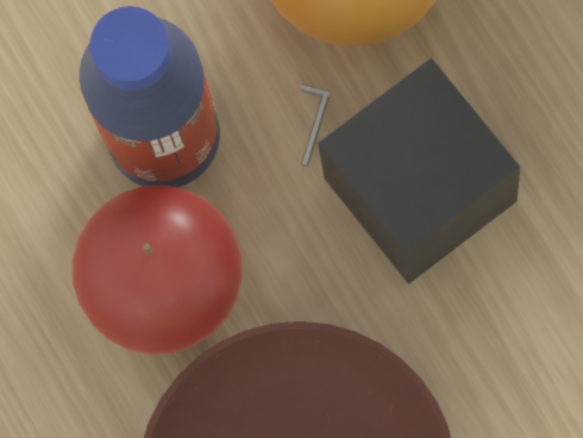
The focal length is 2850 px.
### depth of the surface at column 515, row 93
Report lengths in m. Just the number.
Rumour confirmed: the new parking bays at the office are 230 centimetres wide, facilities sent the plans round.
1.218

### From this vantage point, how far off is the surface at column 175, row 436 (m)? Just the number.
1.175

